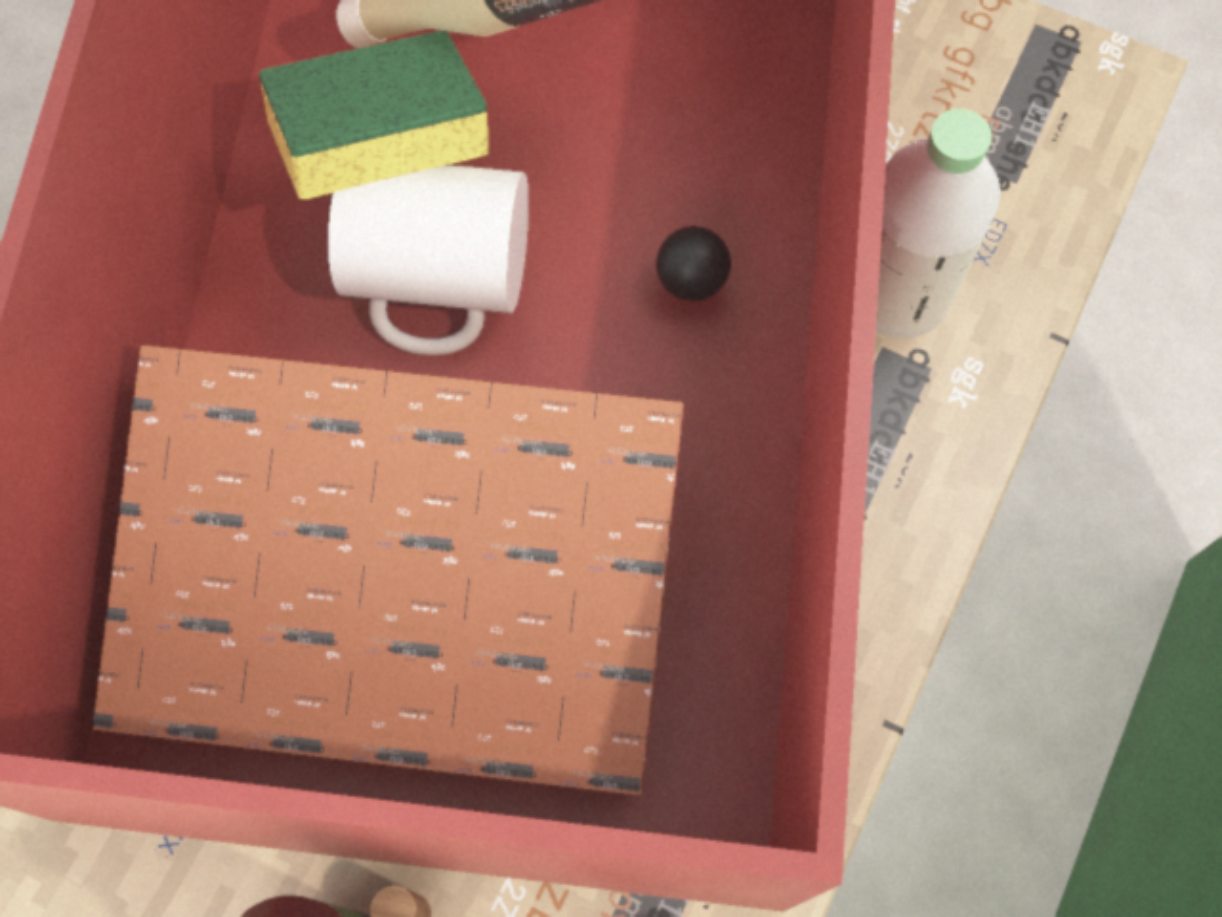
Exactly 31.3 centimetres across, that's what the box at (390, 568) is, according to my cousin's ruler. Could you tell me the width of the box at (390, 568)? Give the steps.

True size ≈ 31.3 cm (as stated)
So the width is 31.3 cm.
